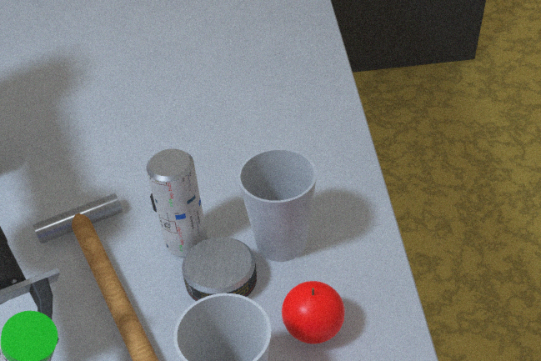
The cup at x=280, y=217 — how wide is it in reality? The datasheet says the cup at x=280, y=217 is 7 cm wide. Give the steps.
True span = 7.0 cm (your figure)
Answer: 7.0 cm
